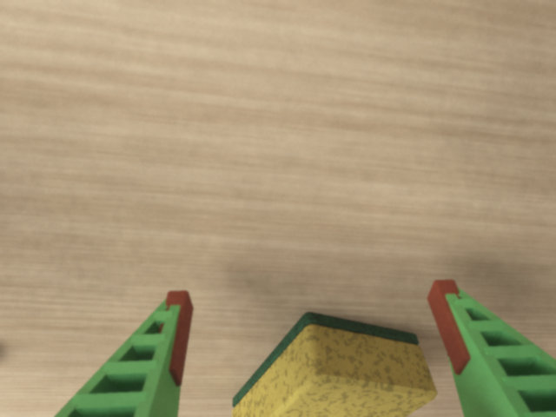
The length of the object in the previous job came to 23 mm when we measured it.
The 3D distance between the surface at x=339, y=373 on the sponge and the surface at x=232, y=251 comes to 71 mm.
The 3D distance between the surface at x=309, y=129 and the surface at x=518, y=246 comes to 109 mm.
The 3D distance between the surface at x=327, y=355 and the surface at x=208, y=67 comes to 129 mm.
